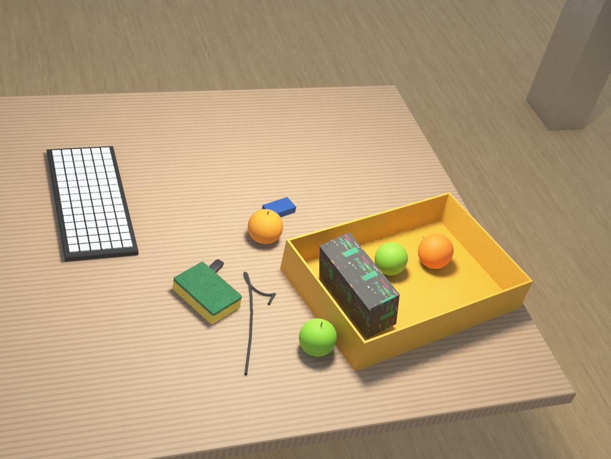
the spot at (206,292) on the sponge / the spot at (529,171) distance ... 181 centimetres
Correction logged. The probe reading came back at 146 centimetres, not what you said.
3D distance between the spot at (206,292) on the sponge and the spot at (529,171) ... 146 centimetres
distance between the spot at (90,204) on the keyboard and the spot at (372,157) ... 50 centimetres
